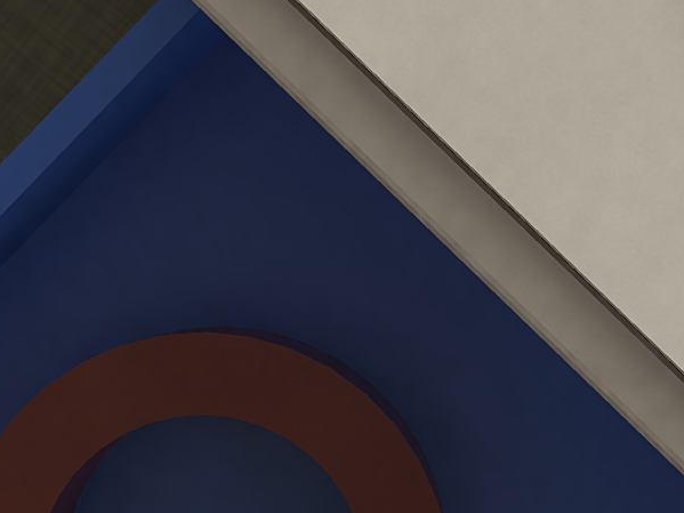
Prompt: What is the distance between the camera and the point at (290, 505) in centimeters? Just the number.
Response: 57.6

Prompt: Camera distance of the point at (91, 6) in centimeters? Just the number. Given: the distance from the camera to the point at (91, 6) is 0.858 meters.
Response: 85.8

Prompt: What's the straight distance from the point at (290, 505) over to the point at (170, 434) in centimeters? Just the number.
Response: 3.5

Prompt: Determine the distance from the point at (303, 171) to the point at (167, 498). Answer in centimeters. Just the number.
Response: 8.8

